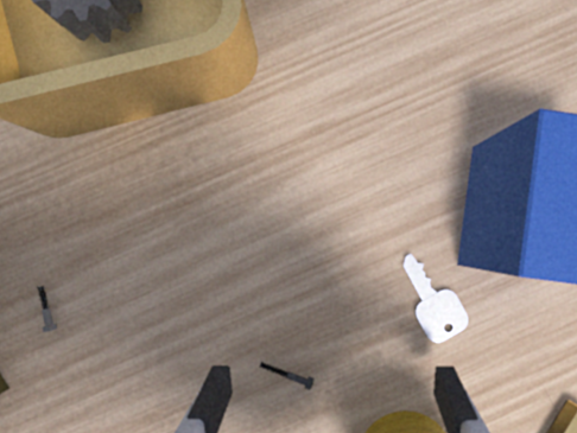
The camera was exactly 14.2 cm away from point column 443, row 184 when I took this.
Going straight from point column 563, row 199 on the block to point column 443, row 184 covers 4.8 cm.
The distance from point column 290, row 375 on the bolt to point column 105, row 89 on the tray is 10.7 cm.
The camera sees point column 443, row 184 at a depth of 14.2 cm.
